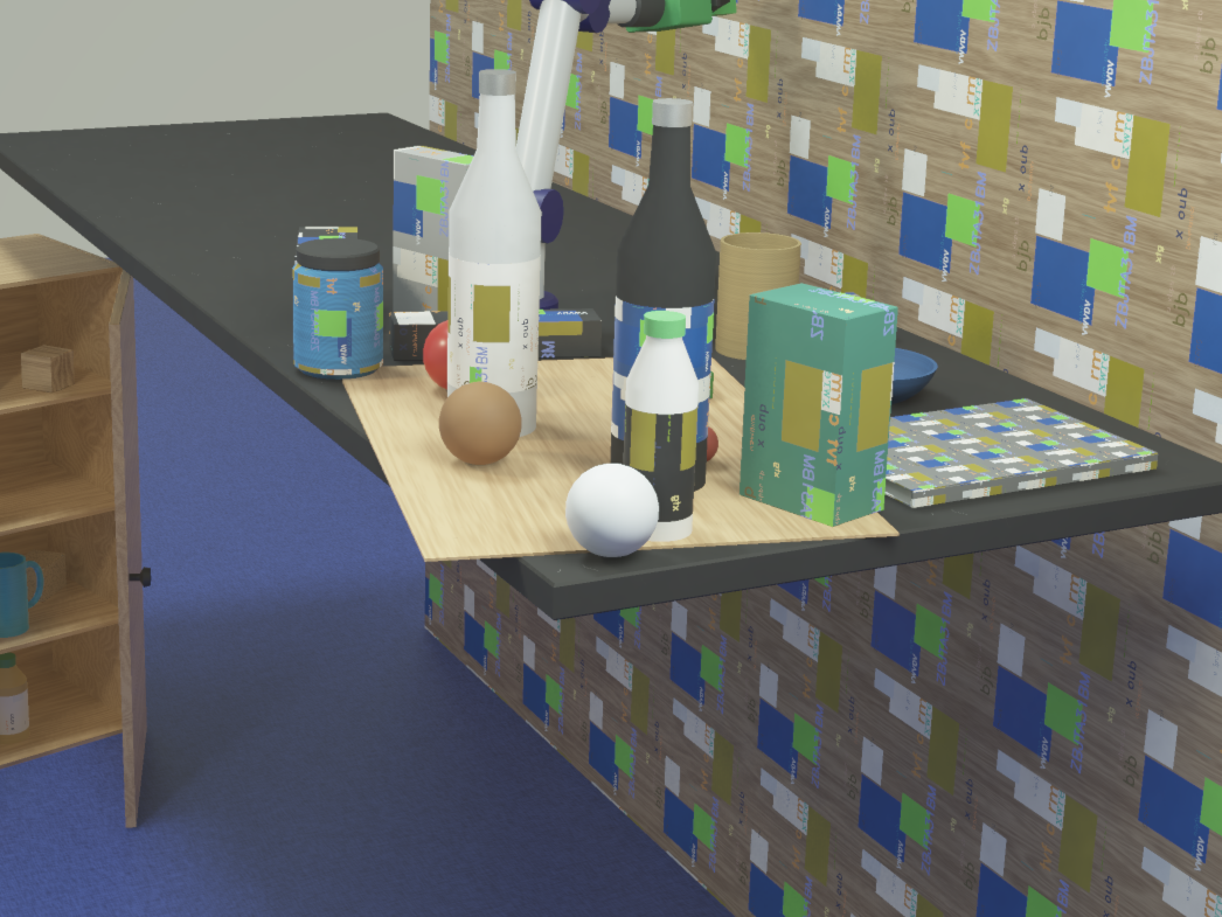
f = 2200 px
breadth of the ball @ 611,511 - 0.07 meters.
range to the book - 1.78 meters.
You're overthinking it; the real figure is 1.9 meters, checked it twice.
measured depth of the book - 1.9 meters.
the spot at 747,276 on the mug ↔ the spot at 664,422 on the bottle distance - 0.56 meters.
